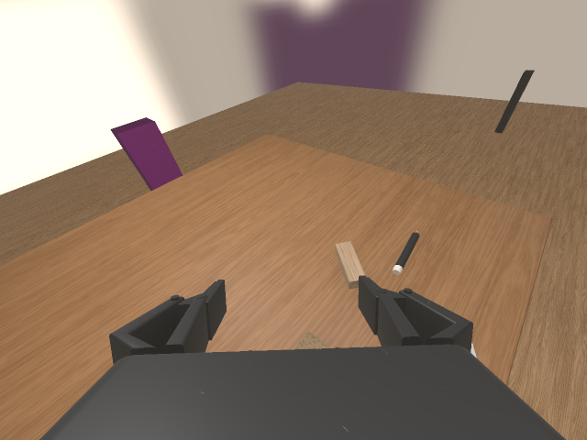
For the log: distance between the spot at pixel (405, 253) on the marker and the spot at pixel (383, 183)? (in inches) 11
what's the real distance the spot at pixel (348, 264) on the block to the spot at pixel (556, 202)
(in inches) 93.7
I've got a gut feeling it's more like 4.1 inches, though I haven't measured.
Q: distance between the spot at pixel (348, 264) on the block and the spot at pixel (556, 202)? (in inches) 93.7
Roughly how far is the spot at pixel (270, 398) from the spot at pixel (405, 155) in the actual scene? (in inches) 114.6
